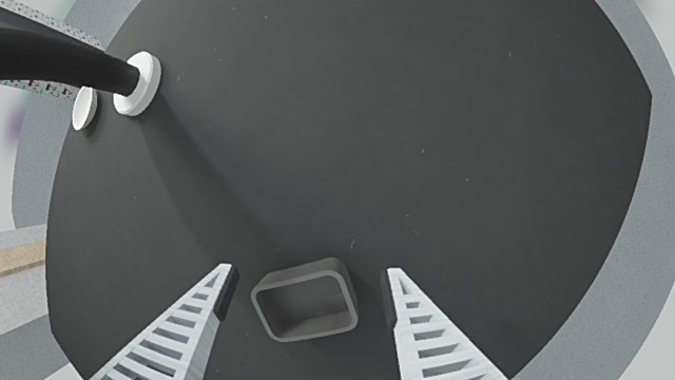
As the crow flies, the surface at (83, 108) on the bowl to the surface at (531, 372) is 2312mm.
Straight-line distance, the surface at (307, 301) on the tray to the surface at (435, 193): 167mm.
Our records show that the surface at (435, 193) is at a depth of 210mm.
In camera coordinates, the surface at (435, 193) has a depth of 210mm.
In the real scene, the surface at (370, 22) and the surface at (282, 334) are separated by 323mm, point to point.
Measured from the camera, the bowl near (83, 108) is 234mm away.
